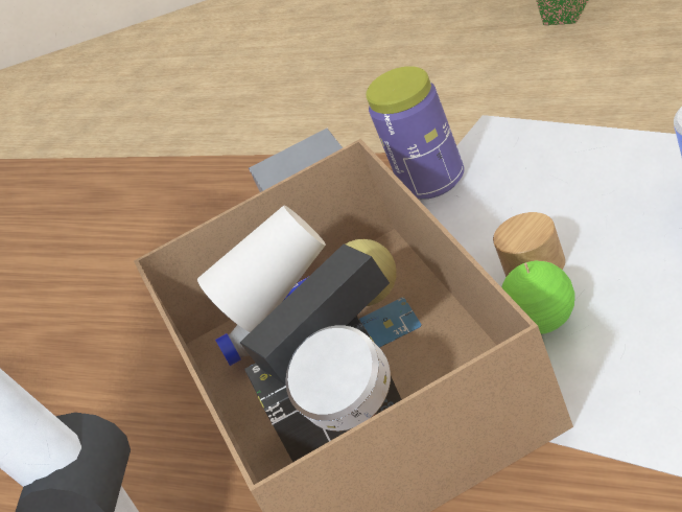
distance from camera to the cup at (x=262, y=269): 49.5 inches
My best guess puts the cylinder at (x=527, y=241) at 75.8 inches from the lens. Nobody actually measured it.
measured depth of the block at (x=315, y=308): 46.1 inches
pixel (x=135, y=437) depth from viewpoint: 52.5 inches
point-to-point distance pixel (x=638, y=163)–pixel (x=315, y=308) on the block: 16.4 inches
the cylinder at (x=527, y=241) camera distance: 50.3 inches
